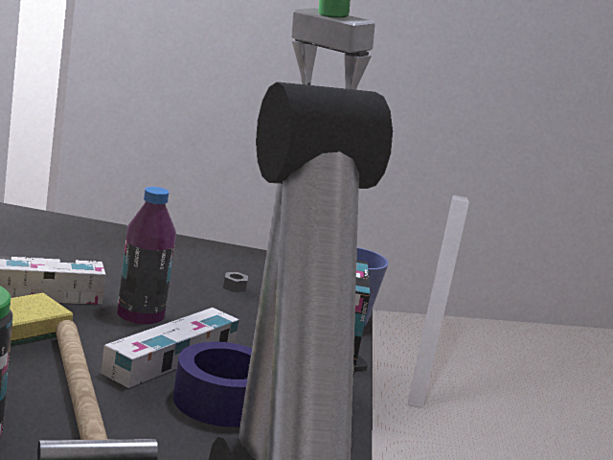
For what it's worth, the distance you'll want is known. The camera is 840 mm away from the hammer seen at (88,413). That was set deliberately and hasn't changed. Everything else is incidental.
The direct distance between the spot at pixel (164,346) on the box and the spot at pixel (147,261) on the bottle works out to 116 mm.
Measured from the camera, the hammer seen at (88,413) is 840 mm away.
